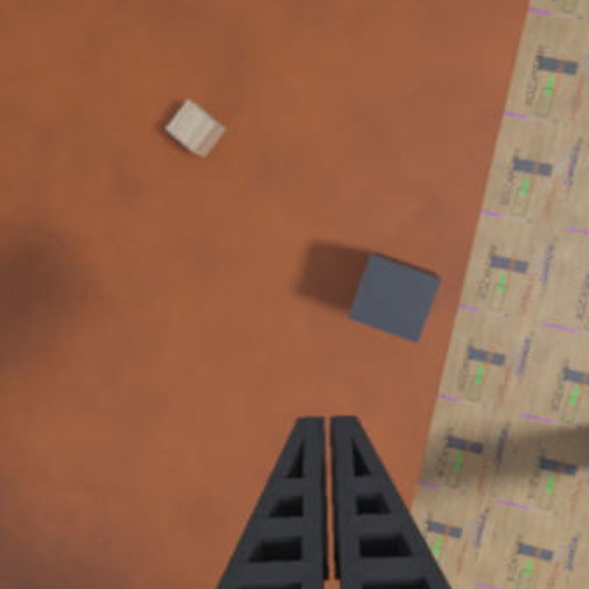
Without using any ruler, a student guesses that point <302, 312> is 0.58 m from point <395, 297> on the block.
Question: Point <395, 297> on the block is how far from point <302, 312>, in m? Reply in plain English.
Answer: About 0.097 m apart.

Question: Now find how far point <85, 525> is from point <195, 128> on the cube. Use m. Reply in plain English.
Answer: They're about 0.33 m apart.

